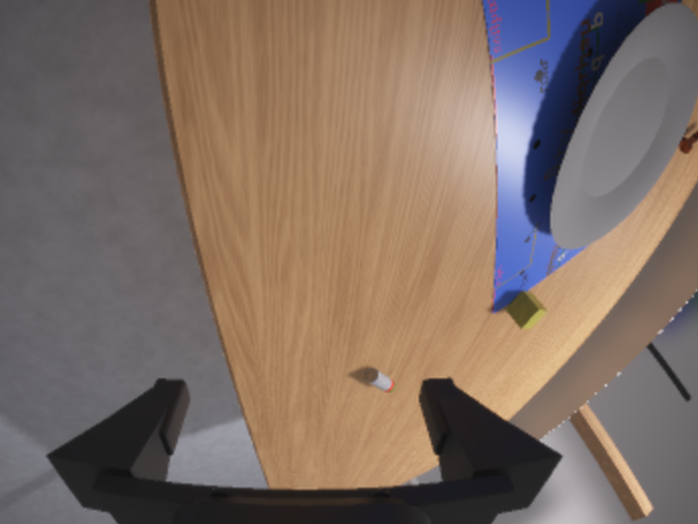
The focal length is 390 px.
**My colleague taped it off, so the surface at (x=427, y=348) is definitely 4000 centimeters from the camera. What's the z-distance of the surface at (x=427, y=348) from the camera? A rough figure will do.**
About 38 centimeters, going by the photo. Is 4000 centimeters a typo?

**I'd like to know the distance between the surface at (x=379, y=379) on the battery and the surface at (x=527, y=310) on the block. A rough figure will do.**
17 centimeters.

